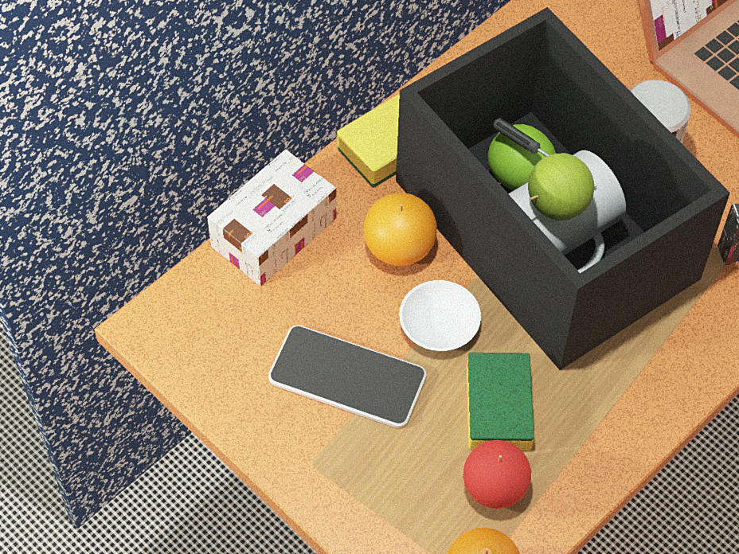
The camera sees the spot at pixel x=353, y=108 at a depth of 2.4 metres.
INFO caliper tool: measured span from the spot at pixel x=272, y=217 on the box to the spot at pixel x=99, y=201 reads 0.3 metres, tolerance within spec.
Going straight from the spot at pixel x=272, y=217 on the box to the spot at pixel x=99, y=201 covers 0.3 metres.
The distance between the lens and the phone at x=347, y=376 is 1.7 metres.
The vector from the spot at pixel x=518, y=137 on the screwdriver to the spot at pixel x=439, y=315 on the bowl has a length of 0.2 metres.
